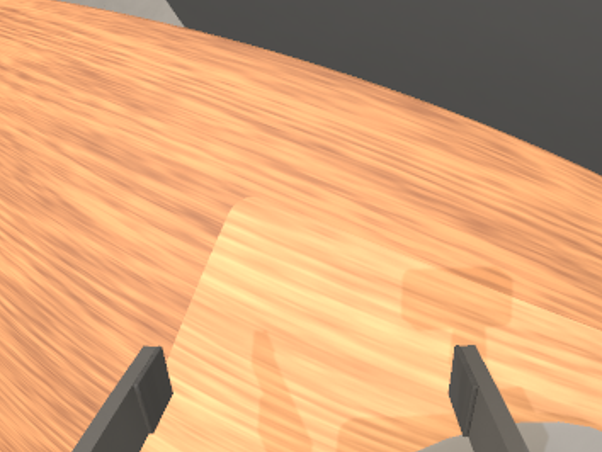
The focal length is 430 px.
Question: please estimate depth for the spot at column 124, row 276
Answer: Its depth is about 9.5 in.

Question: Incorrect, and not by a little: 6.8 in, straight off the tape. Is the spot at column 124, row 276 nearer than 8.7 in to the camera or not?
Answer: yes

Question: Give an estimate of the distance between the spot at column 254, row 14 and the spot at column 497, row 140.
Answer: It comes to 18.4 in.

